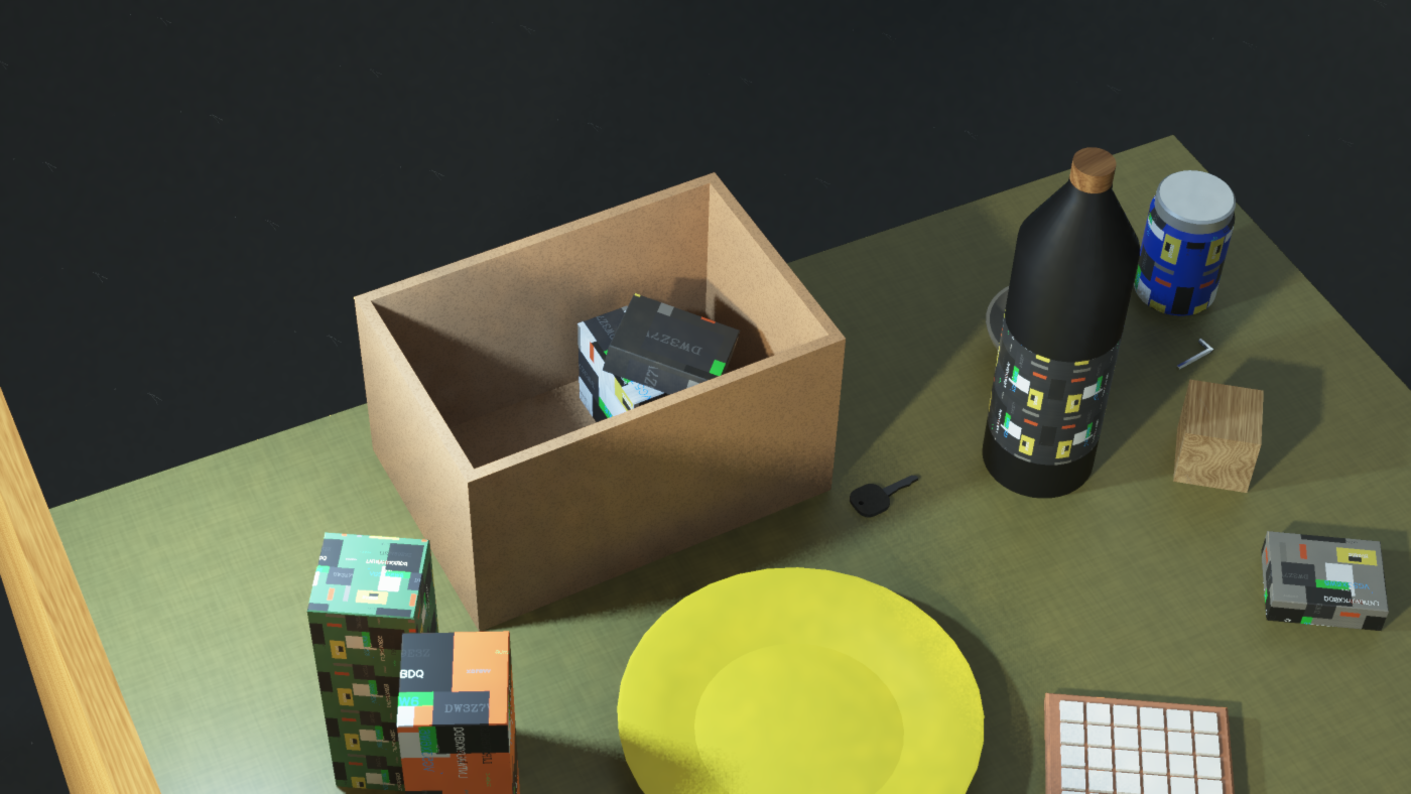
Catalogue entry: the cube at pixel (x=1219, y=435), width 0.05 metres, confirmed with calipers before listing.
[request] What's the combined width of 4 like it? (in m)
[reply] 0.2 metres.
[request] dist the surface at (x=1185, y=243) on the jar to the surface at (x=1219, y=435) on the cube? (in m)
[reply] ~0.15 metres.
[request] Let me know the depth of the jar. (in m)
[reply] ~1.52 metres.
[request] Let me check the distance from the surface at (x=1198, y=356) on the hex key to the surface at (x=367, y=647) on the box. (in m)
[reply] ~0.62 metres.
